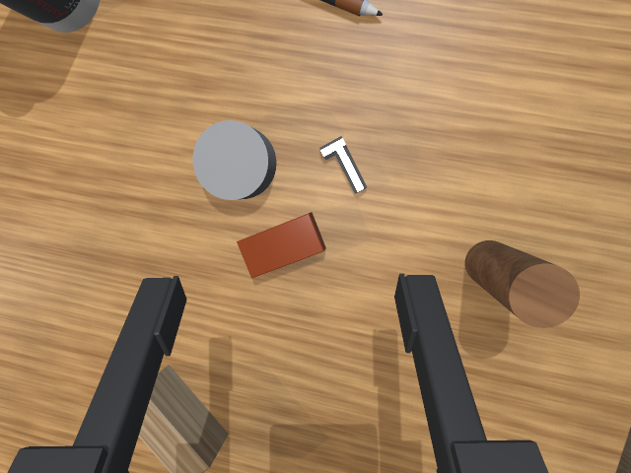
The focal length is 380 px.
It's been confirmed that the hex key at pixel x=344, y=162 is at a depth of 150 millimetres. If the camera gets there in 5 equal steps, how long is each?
30 millimetres.
